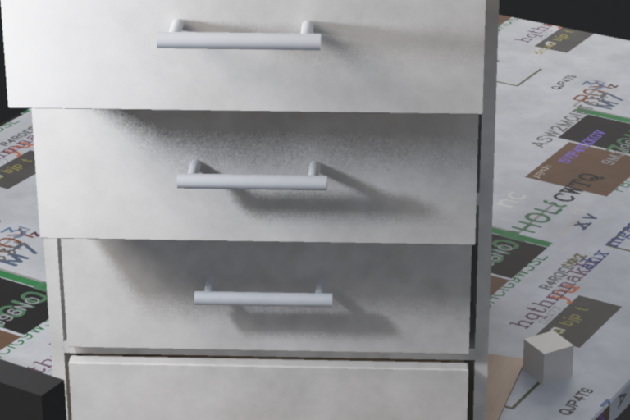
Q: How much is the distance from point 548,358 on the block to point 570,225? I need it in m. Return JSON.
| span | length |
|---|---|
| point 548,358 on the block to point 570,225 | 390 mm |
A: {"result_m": 0.39}
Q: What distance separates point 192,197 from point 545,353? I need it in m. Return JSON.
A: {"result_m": 0.58}
